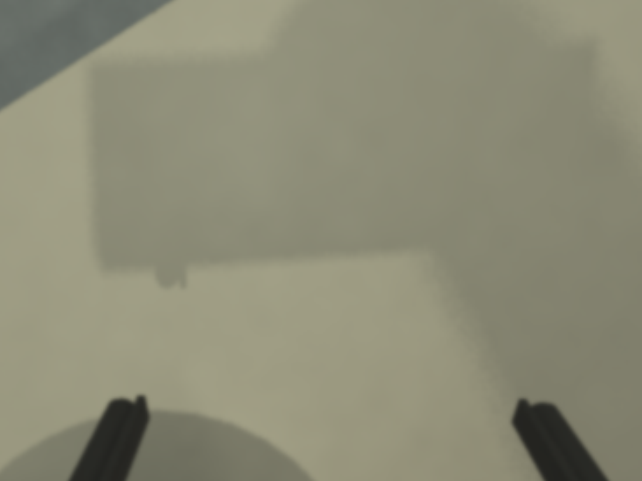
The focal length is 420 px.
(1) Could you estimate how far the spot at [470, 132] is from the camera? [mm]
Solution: 184 millimeters.
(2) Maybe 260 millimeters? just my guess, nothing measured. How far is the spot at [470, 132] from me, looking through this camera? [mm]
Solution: 184 millimeters.
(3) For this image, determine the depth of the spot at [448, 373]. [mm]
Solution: 182 millimeters.
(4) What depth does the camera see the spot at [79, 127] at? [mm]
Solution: 159 millimeters.
